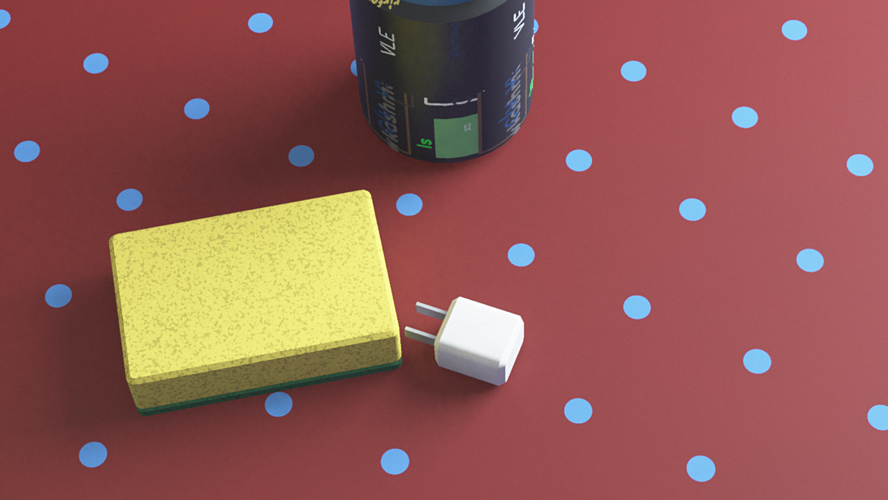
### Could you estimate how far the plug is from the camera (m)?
Maybe 0.814 m.

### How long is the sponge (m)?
Around 0.112 m long.

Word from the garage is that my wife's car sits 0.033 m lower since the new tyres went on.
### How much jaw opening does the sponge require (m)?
It's about 0.078 m across.

